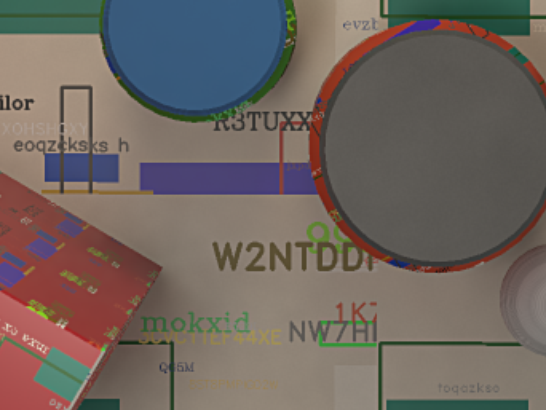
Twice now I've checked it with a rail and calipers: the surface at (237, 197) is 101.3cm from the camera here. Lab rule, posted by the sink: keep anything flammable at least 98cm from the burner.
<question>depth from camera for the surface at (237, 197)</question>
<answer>101.3cm</answer>
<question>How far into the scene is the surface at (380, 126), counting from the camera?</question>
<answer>89.4cm</answer>
